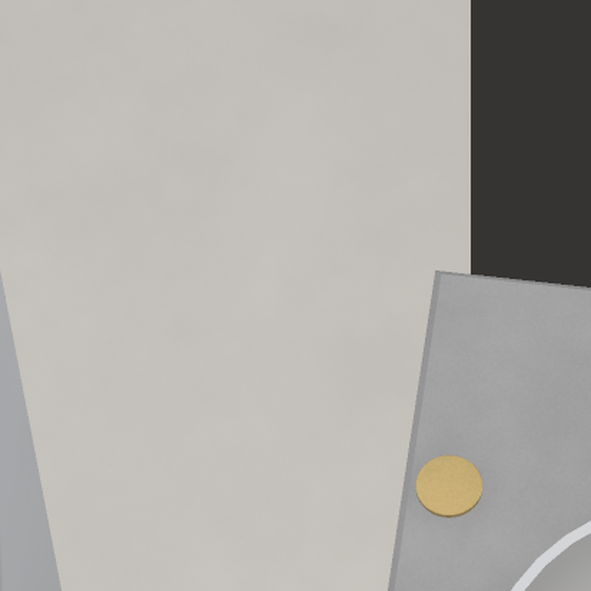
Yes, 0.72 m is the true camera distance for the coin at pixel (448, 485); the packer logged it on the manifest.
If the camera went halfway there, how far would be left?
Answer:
0.36 m
